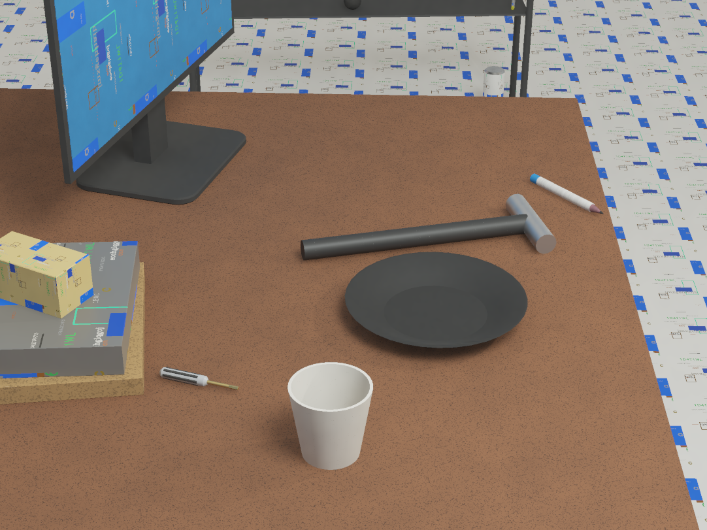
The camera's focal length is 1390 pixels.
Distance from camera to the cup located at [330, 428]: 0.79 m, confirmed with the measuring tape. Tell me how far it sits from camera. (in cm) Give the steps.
Distance = 79.0 cm (from the question)
Answer: 79.0 cm
